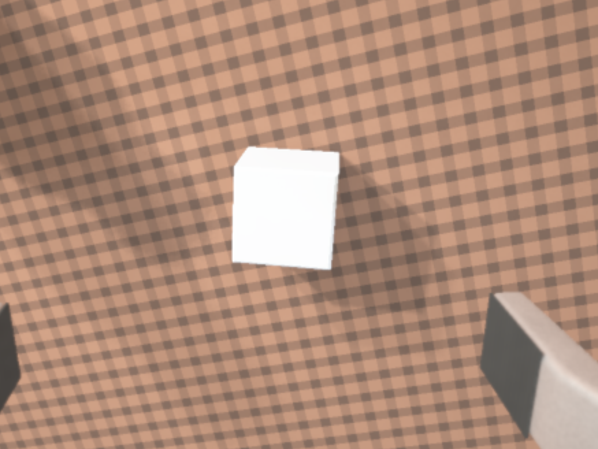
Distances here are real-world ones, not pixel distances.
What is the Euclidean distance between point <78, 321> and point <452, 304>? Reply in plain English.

The distance from point <78, 321> to point <452, 304> is 15.2 centimeters.

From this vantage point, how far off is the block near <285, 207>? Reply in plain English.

The depth of the block near <285, 207> is 19.1 centimeters.

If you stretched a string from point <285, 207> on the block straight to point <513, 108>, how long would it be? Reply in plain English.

A straight line from point <285, 207> on the block to point <513, 108> would be 8.6 centimeters long.

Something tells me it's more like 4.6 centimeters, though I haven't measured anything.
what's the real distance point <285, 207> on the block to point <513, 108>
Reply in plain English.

As the crow flies, point <285, 207> on the block to point <513, 108> is 8.6 centimeters.

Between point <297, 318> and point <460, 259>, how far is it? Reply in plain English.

The segment joining point <460, 259> and point <297, 318> has a length of 6.6 centimeters.

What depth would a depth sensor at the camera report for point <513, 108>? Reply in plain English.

The camera sees point <513, 108> at a depth of 20.9 centimeters.

